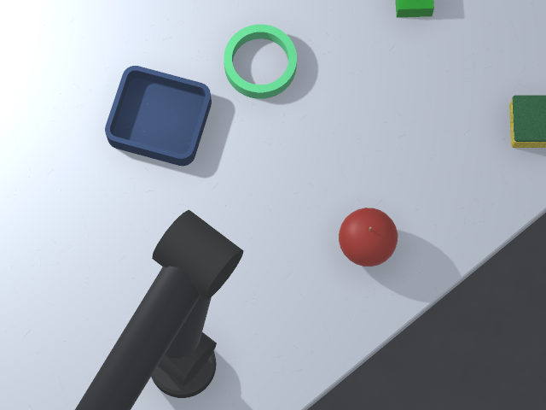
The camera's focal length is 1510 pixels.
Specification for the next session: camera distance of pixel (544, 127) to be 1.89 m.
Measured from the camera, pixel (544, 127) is 1.98 m away.
